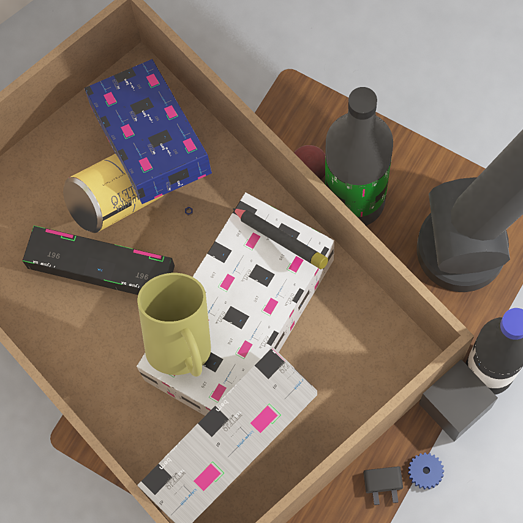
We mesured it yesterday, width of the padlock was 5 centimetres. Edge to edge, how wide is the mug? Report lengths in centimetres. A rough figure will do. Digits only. 7
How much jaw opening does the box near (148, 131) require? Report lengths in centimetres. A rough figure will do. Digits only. 10
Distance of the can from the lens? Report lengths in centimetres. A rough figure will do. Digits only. 158
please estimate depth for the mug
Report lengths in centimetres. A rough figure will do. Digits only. 145
